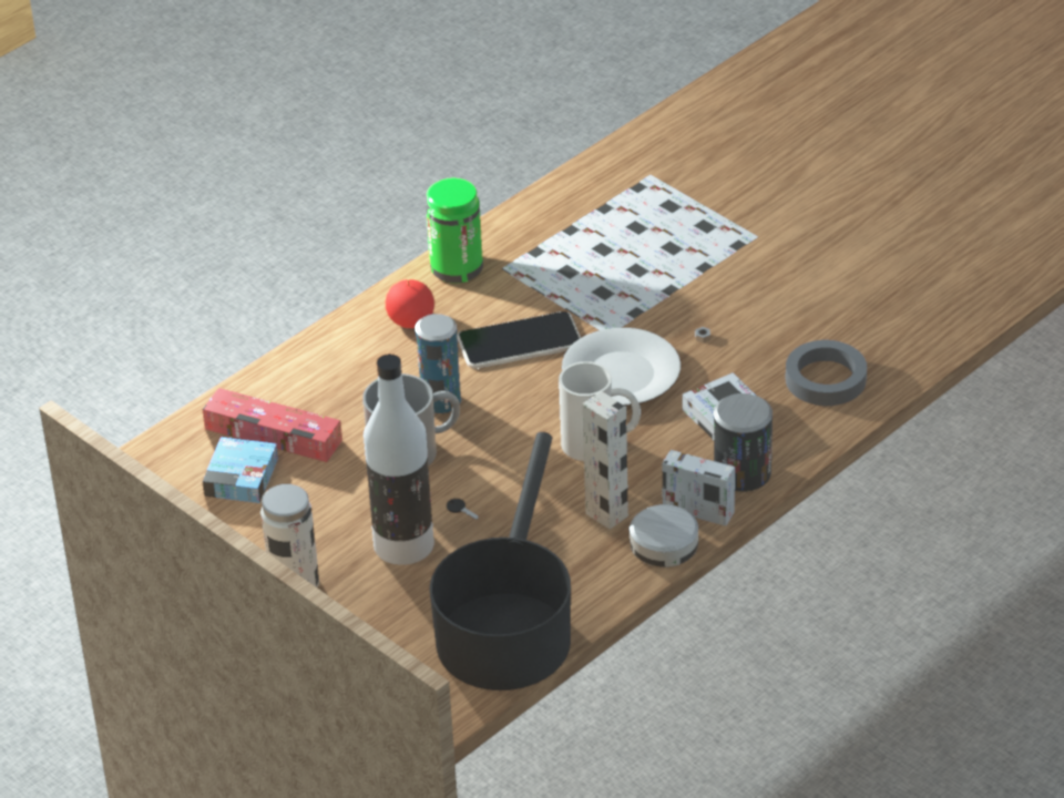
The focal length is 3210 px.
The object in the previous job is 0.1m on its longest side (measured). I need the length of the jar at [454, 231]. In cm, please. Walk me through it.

Depth: about 439.8 cm
Endpoints: (451, 178), (458, 283)
Size in the image = sqrt((458 - 451)^2 + (283 - 178)^2) = 105 px
True size = depth * size in the image / focal length = 439.8 * 105 / 3210 = 14.4 cm
